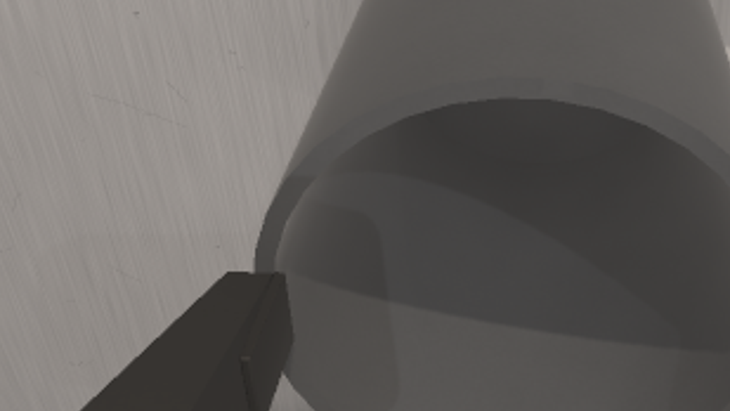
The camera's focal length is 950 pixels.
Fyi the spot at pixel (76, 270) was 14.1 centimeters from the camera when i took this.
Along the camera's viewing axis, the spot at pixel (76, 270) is 14.1 centimeters out.
